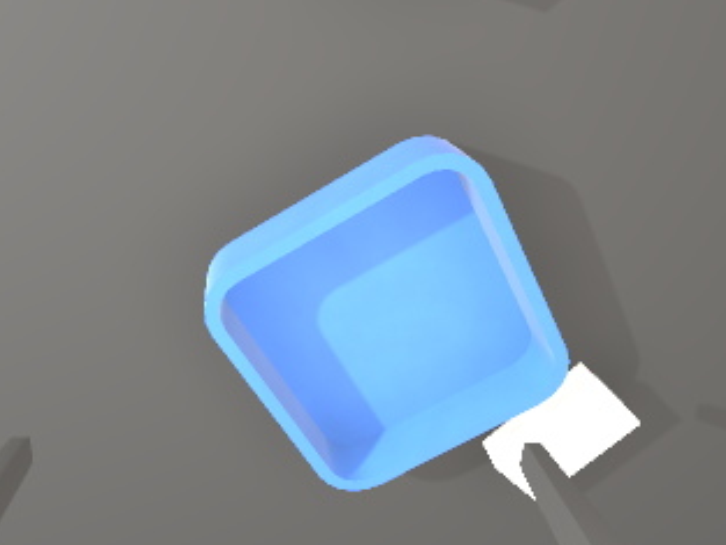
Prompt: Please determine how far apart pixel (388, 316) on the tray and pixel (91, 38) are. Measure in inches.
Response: 6.8 inches.

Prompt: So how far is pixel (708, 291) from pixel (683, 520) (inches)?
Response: 6.3 inches.

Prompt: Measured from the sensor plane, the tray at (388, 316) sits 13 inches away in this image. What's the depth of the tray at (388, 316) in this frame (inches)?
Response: 13 inches.

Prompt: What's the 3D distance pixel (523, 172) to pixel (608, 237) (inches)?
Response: 2.4 inches.

